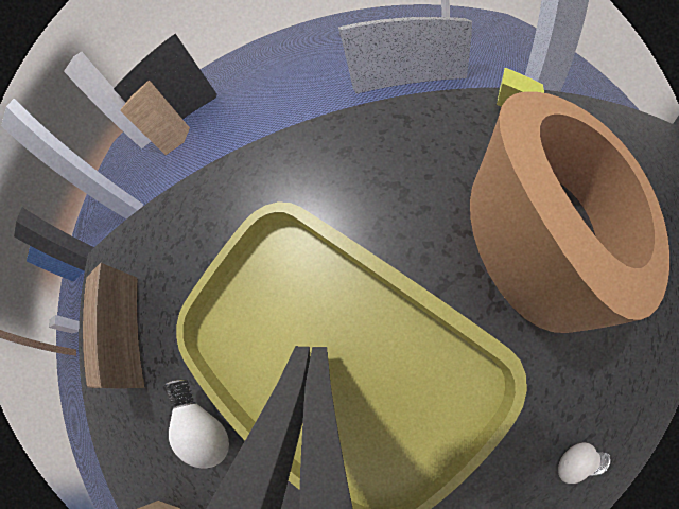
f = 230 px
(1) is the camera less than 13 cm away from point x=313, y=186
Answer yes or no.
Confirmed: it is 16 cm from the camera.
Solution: No.
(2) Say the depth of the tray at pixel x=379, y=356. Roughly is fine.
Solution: 11 cm.
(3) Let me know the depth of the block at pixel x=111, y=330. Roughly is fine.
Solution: The camera is 12 cm from the block at pixel x=111, y=330.
